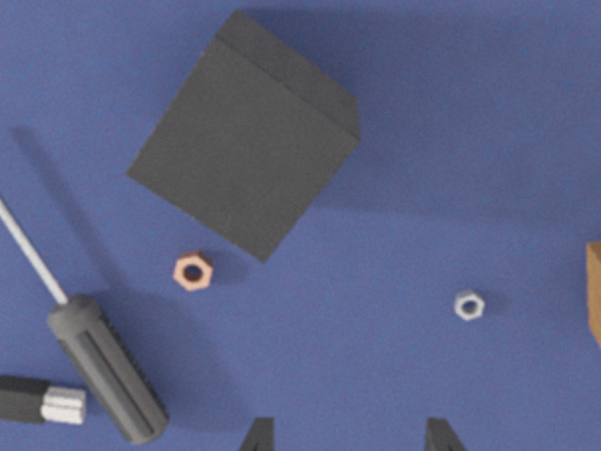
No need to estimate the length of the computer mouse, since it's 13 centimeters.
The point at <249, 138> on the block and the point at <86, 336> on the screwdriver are 11 centimeters apart.
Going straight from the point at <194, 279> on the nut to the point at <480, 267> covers 11 centimeters.
